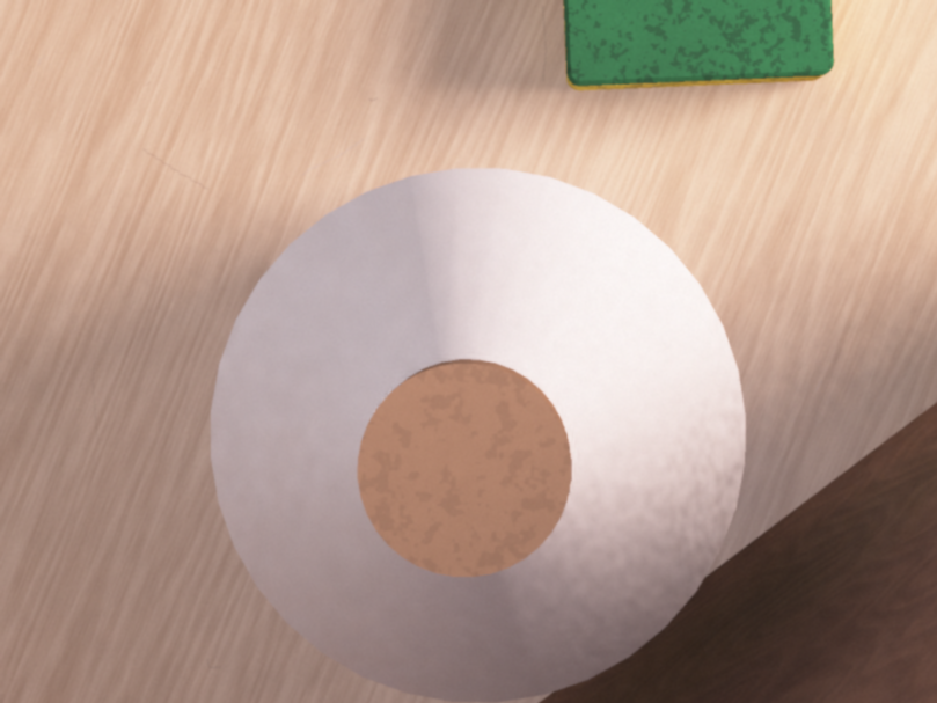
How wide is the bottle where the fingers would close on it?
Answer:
around 87 mm
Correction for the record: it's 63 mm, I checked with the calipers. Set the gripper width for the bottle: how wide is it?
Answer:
63 mm
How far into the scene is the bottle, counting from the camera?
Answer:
around 327 mm
